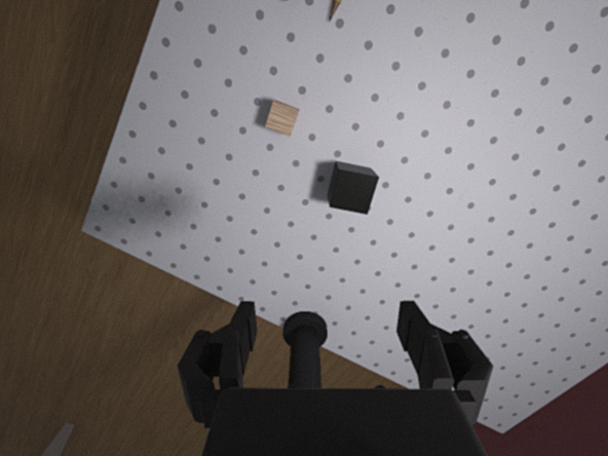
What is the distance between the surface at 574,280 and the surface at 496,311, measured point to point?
Around 5.7 inches.

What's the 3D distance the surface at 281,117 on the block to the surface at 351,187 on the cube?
Around 5.4 inches.

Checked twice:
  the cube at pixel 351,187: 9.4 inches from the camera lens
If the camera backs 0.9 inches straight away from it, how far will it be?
10.3 inches.

